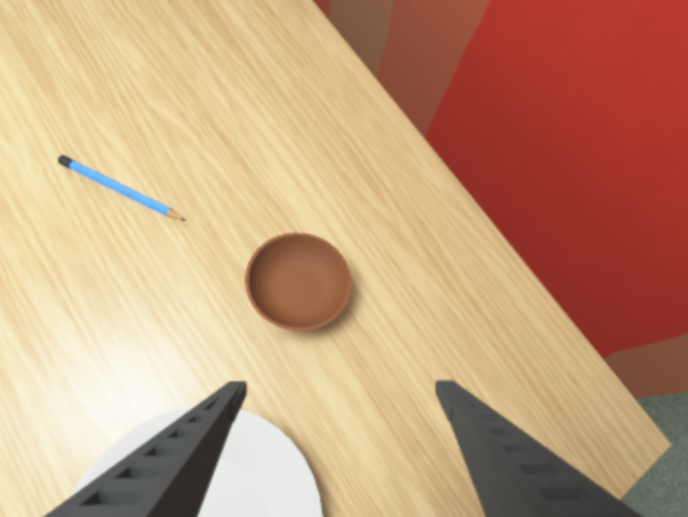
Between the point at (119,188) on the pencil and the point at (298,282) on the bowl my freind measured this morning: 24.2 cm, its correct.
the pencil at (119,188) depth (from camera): 49.7 cm
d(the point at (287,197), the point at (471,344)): 30.4 cm
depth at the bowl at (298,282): 48.8 cm
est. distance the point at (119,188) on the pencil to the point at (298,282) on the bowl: 24.2 cm
